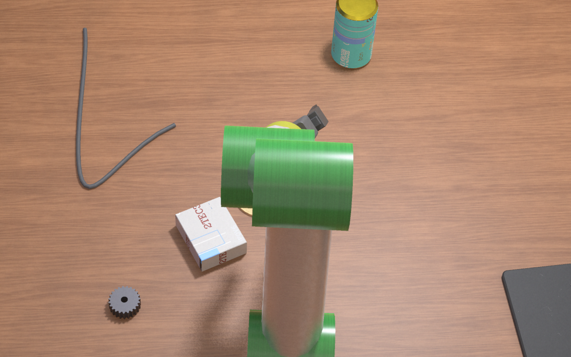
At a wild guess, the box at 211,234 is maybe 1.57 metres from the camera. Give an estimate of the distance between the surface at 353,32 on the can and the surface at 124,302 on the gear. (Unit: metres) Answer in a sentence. From the surface at 353,32 on the can to the surface at 124,302 on the gear it is 0.56 metres.
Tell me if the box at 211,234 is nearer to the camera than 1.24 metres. no
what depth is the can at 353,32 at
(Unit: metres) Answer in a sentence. In camera coordinates, the can at 353,32 has a depth of 2.08 metres.
